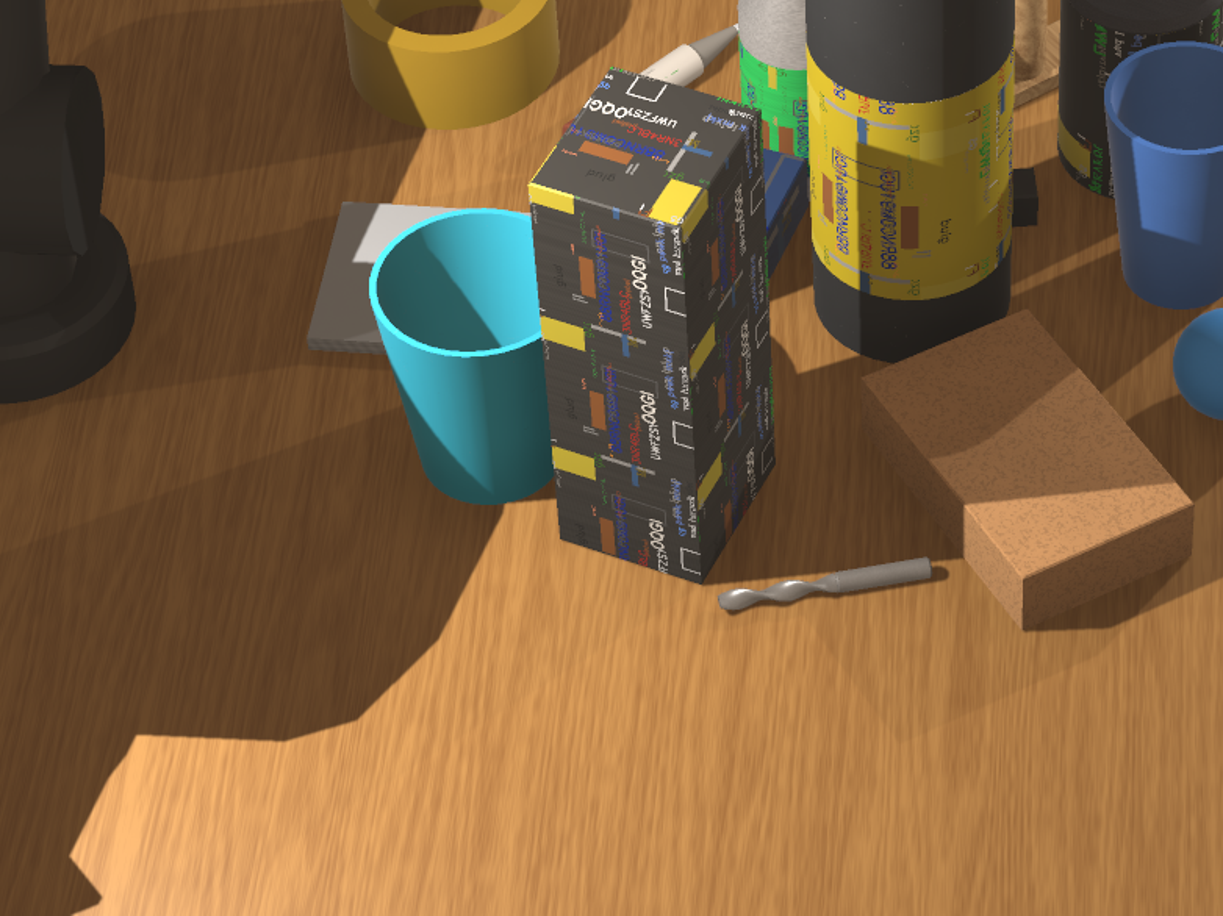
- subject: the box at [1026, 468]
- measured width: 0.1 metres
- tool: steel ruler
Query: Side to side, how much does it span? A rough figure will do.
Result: No need to estimate: it's 0.1 metres.
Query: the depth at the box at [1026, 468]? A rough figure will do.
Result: It's 2.1 metres away.
